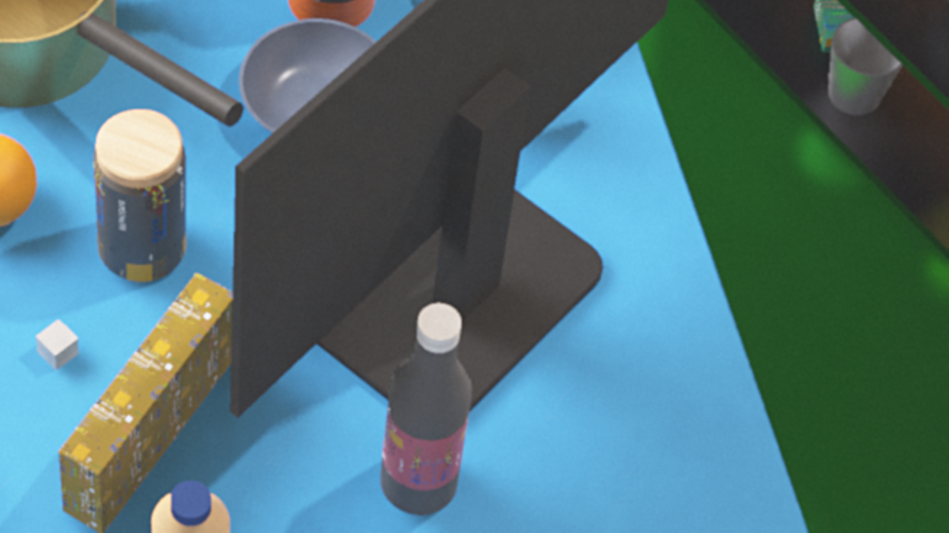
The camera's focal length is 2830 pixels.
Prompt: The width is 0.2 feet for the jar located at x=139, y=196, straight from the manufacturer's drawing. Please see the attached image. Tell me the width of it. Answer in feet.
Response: The physical width of the jar located at x=139, y=196 comes out to 0.2 feet.

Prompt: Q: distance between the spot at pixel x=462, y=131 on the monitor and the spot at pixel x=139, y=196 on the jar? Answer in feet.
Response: The segment joining the spot at pixel x=462, y=131 on the monitor and the spot at pixel x=139, y=196 on the jar has a length of 0.8 feet.

